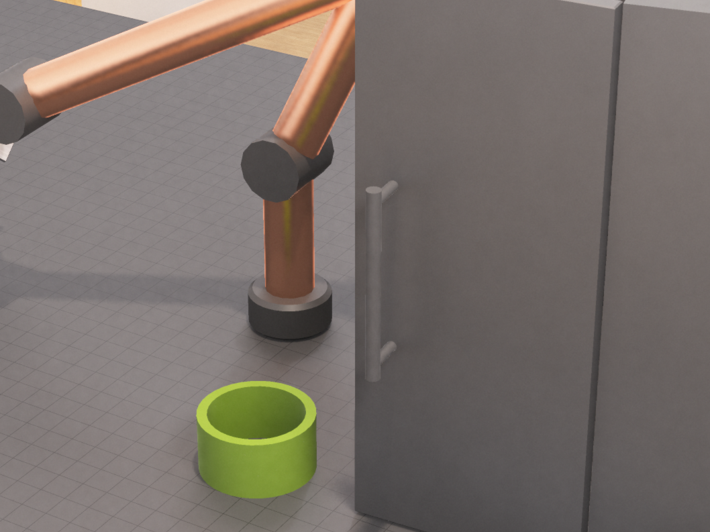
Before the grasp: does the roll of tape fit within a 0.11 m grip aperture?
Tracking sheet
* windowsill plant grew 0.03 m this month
Yes

